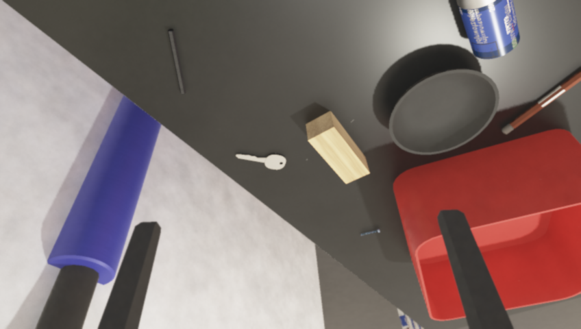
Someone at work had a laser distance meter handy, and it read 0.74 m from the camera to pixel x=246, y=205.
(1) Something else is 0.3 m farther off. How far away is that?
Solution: That would be 1.04 m.
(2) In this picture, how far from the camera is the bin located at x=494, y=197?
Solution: 0.274 m.
